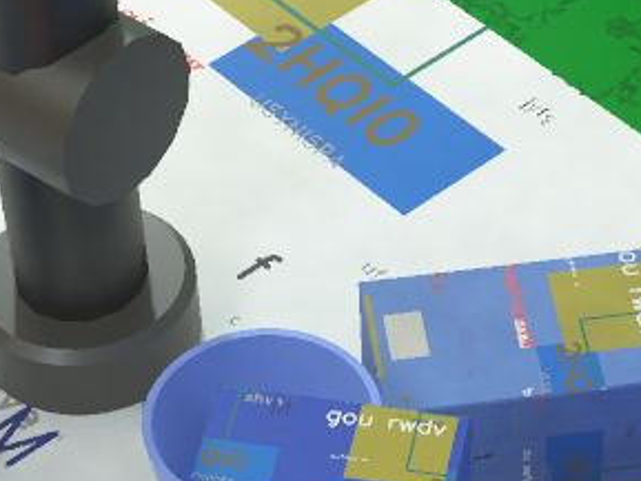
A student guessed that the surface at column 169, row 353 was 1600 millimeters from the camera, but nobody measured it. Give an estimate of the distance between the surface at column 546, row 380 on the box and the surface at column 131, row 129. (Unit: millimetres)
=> 163 millimeters
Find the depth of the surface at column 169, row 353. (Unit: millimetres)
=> 952 millimeters
